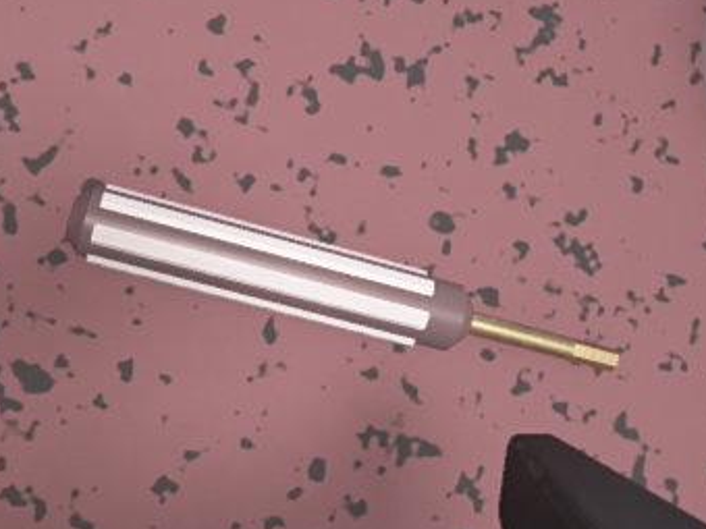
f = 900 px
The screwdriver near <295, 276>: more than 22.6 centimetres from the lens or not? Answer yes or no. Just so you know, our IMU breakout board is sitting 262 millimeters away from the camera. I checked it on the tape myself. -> No
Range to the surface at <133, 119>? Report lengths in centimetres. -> Approximately 17.4 centimetres
